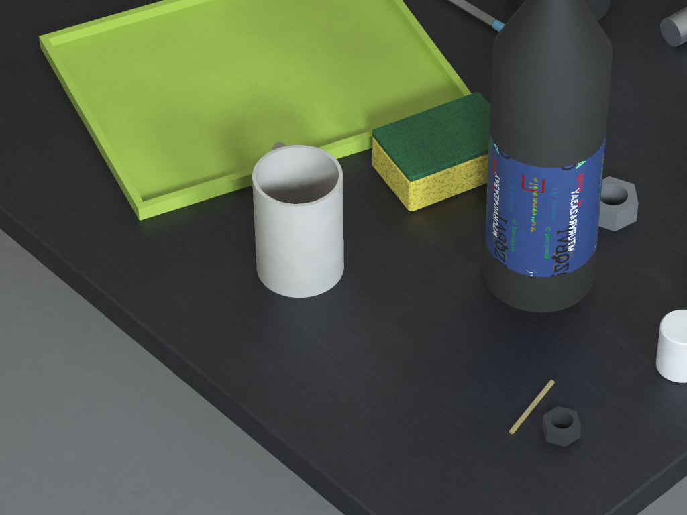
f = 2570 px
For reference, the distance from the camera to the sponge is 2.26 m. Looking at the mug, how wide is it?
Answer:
0.07 m
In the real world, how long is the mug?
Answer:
0.13 m
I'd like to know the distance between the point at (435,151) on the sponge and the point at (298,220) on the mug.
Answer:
0.19 m
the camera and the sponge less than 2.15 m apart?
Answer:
No
